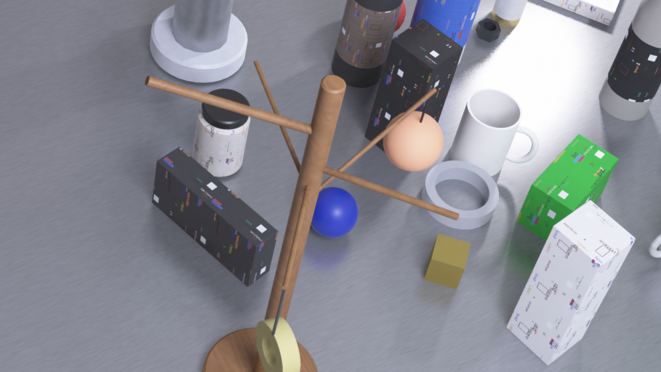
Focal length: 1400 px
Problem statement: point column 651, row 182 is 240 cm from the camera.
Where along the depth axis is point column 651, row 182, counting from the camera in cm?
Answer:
That's 240 centimetres.
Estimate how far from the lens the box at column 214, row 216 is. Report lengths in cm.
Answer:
207 centimetres.
